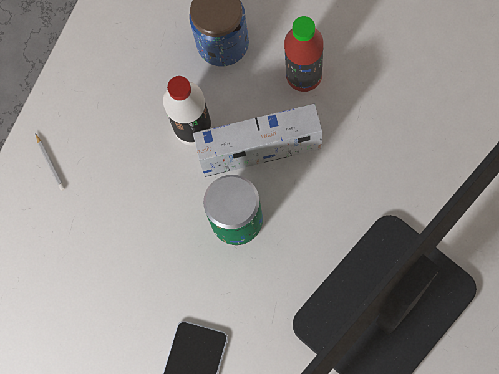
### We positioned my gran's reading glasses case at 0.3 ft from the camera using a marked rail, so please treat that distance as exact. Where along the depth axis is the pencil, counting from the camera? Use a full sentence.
The pencil sits 4.6 ft from the camera.

